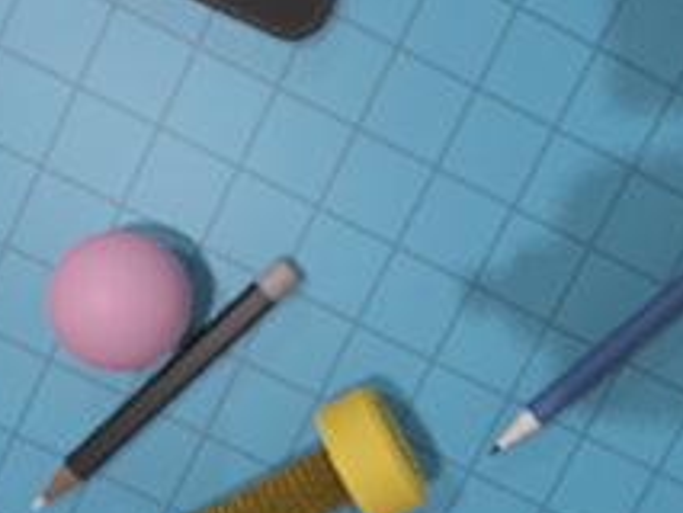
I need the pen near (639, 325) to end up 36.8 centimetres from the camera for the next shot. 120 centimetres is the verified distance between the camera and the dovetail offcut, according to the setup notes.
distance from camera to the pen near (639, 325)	31.8 centimetres
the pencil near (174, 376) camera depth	32.1 centimetres
